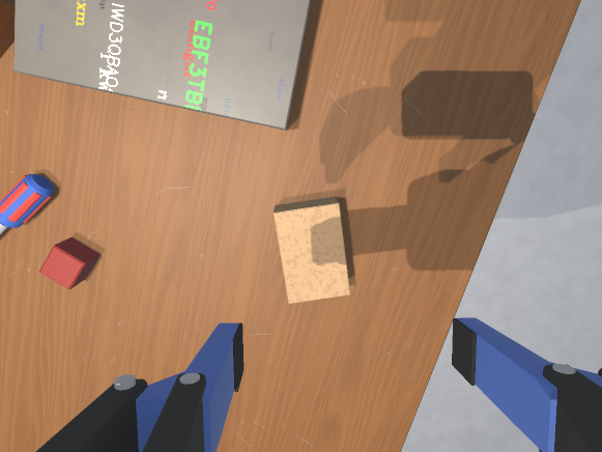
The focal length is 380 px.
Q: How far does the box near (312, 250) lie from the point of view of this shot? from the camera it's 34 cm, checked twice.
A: 34 cm
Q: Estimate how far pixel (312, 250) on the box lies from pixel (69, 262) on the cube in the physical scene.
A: 22 cm
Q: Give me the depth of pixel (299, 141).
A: 35.5 cm
